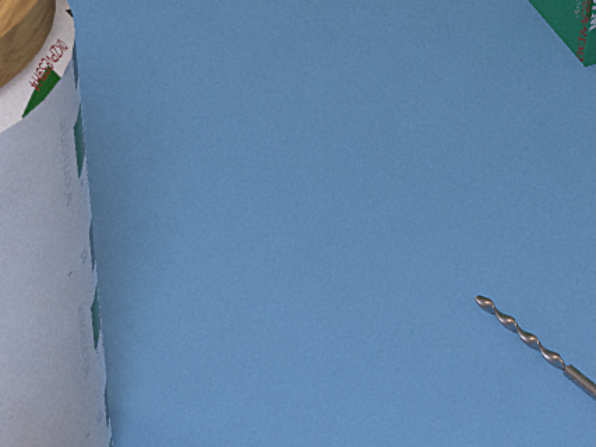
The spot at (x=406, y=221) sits 57 cm from the camera.
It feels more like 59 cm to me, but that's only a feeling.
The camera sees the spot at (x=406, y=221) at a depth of 57 cm.
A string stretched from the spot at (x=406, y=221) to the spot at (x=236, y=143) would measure 6 cm.
